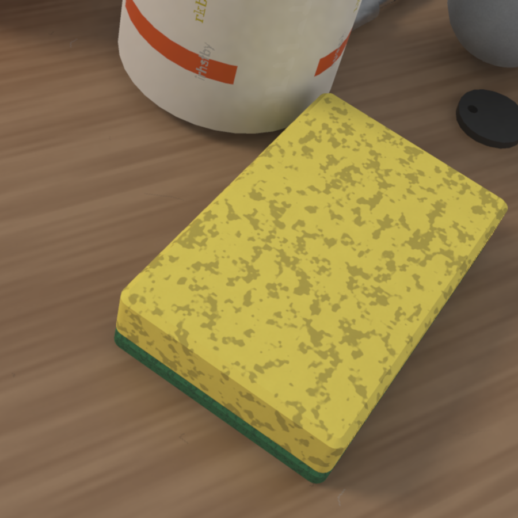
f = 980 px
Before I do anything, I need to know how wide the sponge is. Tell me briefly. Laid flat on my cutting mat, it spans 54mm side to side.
54mm, going by the figure you gave.

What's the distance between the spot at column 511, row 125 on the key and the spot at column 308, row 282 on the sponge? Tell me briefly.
101mm

